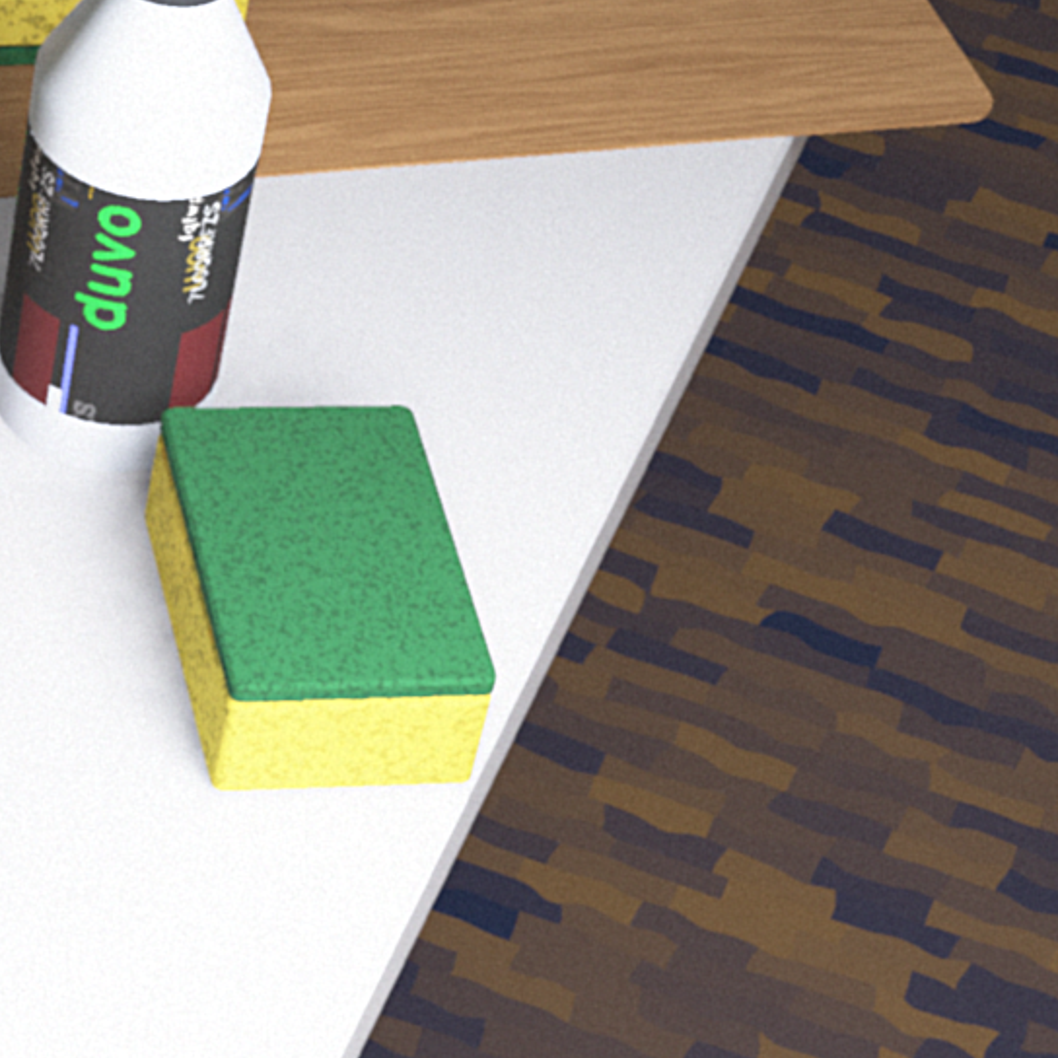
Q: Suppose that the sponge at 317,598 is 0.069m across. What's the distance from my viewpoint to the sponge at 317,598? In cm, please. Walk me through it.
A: Real size: about 6.9 cm (given)
Opposite edges: (174, 631), (459, 560)
Apparent size = sqrt((459 - 174)^2 + (631 - 560)^2) = 294 px
Focal length: about 4380 px
Depth = focal length * real size / apparent size = 4380 * 6.9 / 294 = 102.8 cm
